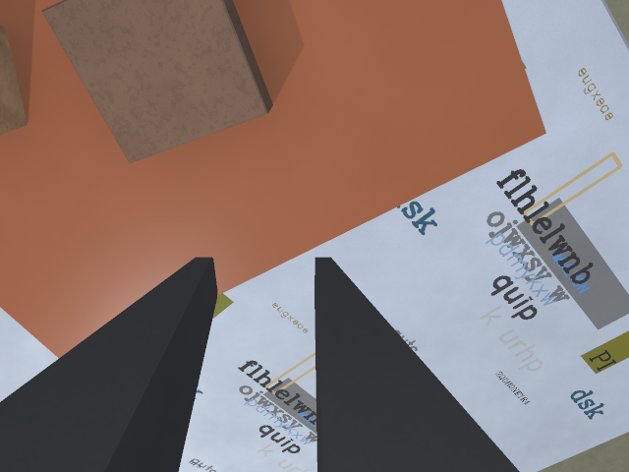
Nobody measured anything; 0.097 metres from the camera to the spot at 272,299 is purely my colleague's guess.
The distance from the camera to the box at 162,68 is 0.206 metres.
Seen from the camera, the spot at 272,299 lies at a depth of 0.3 metres.
